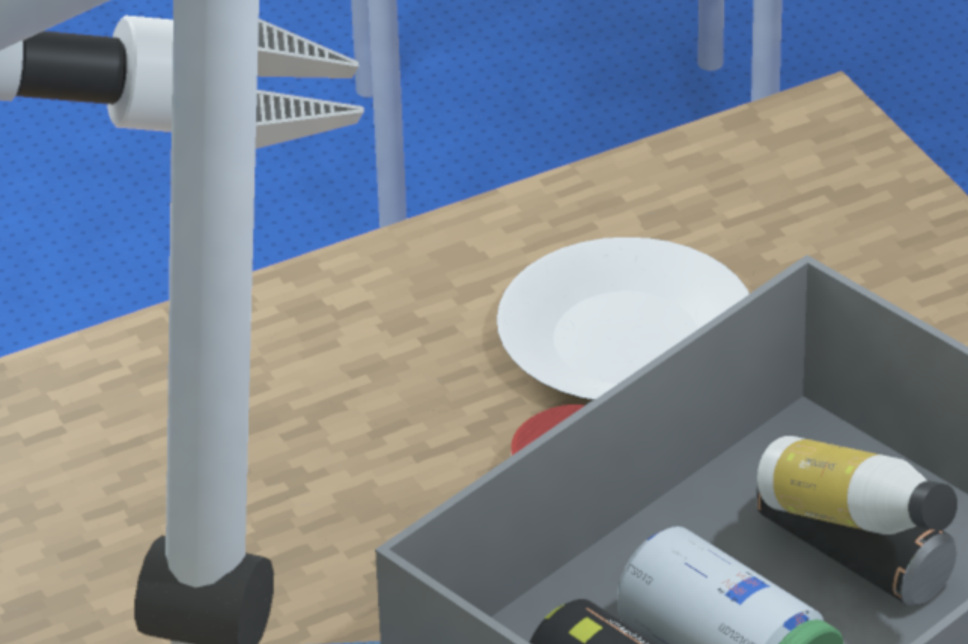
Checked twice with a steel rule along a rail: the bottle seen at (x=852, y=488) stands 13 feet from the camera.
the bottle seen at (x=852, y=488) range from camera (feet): 13
